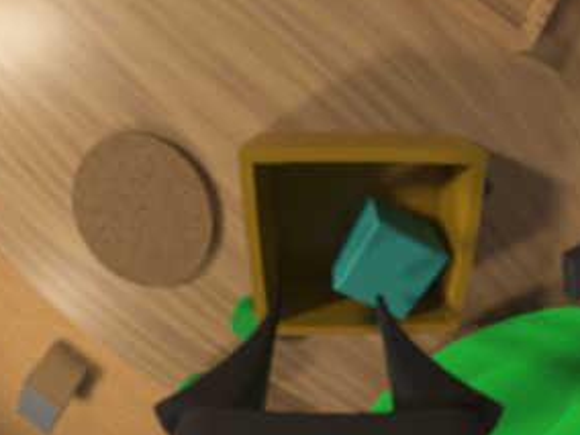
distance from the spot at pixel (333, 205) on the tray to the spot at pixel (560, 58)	0.15 m
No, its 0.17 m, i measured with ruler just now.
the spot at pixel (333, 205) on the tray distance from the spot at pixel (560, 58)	0.17 m
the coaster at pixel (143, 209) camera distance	0.22 m
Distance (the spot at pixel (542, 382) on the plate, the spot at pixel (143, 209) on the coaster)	0.36 m
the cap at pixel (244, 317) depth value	0.23 m
